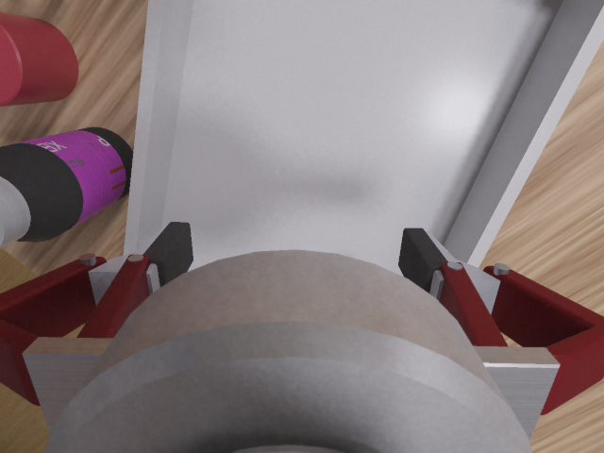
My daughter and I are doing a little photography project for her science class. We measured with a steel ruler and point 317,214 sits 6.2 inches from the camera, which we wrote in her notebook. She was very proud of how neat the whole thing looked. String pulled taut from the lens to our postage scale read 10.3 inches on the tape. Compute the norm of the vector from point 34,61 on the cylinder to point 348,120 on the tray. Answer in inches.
4.3 inches
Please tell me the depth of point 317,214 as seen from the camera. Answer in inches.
6.2 inches
